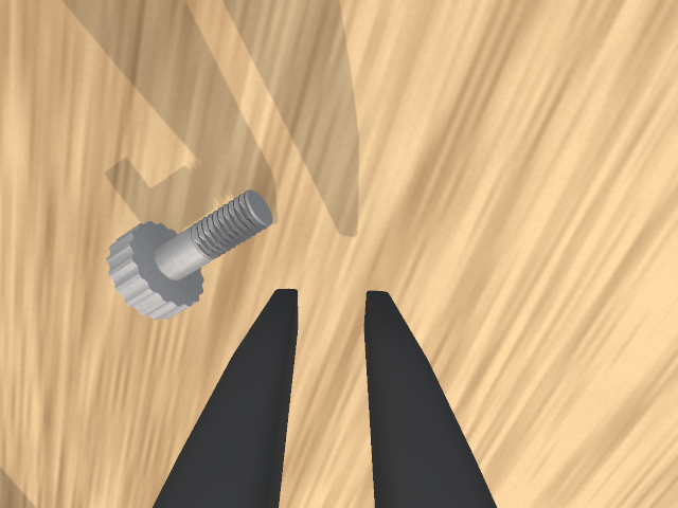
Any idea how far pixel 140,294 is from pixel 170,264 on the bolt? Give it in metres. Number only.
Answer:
0.008
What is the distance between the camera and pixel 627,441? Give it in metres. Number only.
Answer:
0.113
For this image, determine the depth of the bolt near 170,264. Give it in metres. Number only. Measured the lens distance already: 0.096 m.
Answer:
0.096
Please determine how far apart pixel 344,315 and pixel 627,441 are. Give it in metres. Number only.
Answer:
0.075
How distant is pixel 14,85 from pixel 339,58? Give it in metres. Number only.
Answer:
0.068
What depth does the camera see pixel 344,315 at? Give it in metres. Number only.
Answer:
0.112
